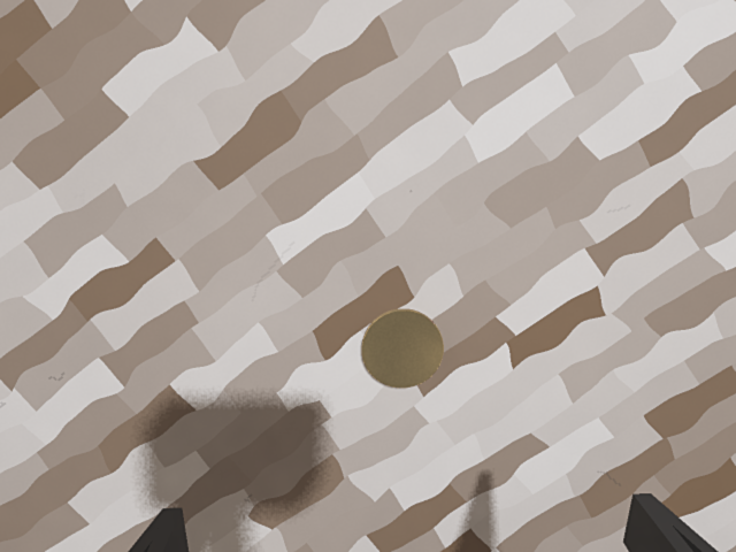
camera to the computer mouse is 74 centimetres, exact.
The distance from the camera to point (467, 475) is 16.1 centimetres.
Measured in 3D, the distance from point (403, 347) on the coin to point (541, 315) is 4.2 centimetres.
